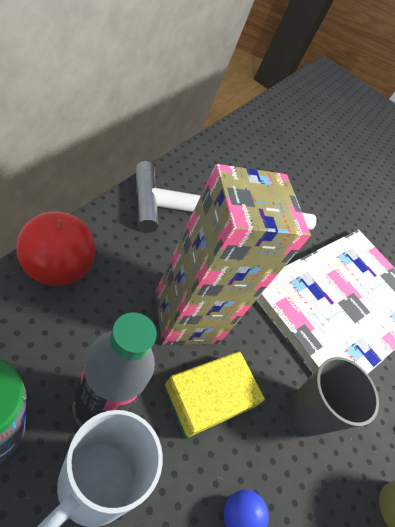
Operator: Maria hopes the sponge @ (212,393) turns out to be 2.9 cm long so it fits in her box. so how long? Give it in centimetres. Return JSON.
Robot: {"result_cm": 9.2}
